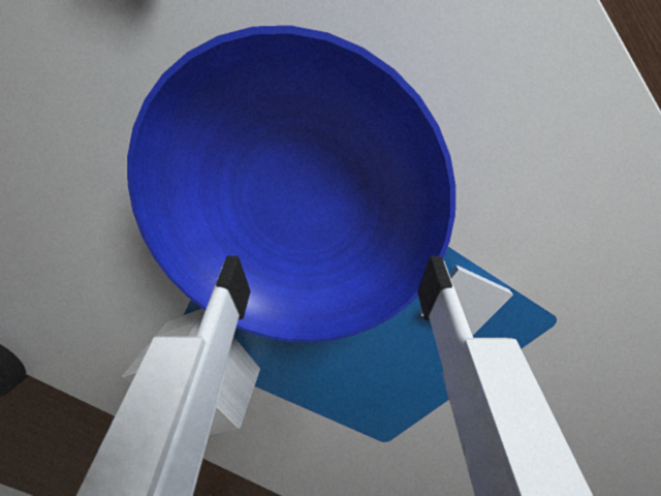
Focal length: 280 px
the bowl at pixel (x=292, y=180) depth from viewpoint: 20.2 centimetres
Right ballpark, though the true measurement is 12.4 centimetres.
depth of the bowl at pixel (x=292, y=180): 12.4 centimetres
